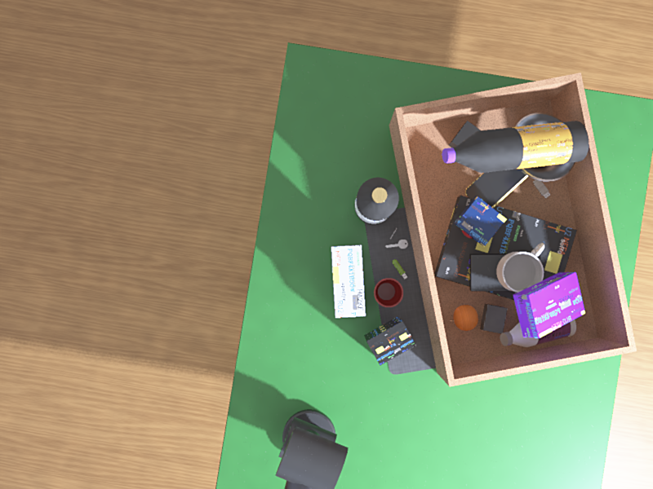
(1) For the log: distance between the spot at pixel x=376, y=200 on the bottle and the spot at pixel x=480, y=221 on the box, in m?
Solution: 0.31 m
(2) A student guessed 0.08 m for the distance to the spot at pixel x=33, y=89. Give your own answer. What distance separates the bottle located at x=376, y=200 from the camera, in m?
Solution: 1.69 m
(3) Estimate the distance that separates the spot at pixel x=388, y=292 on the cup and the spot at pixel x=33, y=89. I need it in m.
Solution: 1.44 m
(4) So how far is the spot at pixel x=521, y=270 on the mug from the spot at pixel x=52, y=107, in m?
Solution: 1.62 m
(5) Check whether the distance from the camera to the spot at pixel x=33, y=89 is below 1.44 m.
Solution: Nope
